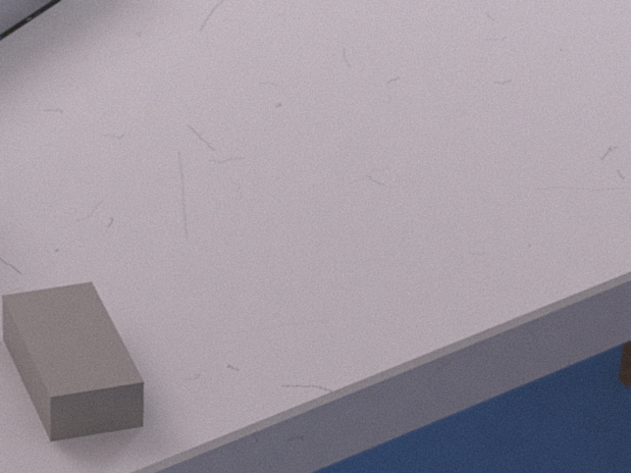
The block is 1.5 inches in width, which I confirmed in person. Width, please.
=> 1.5 inches
